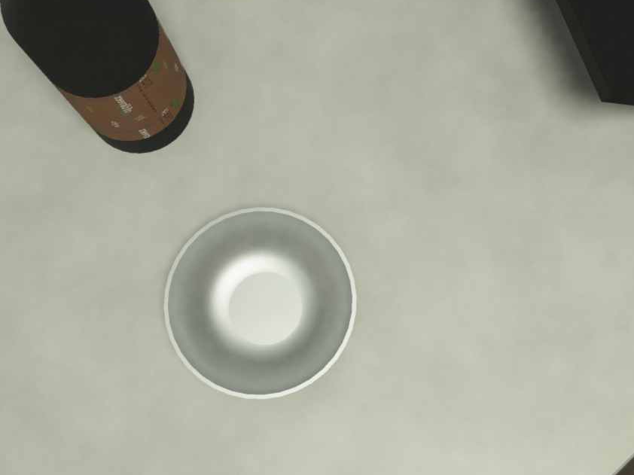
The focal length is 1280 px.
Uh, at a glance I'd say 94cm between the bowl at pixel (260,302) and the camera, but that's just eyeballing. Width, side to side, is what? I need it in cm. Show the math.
Distance ≈ 97.1 cm
Edges: (164, 302), (355, 302)
Apparent size = 355 - 164 = 191 px
True size = distance × apparent size / focal length = 97.1 × 191 / 1280 = 14.5 cm
